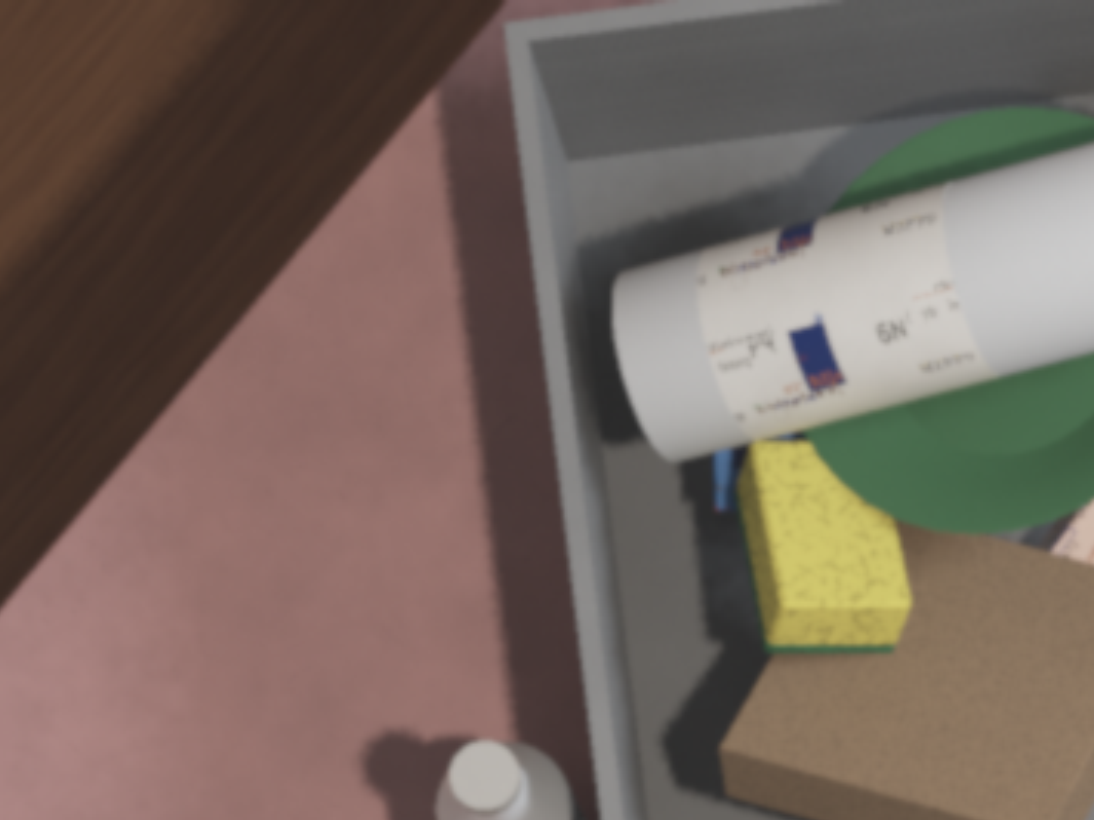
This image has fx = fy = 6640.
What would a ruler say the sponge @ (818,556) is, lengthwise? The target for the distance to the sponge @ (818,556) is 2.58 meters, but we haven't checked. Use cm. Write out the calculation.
Depth ≈ 294.8 cm
Endpoints: (802, 442), (842, 651)
Span in pixels = √((842 − 802)² + (651 − 442)²) = 213 px
Actual span = depth × span in pixels ÷ focal length = 294.8 × 213 ÷ 6640 = 9.5 cm
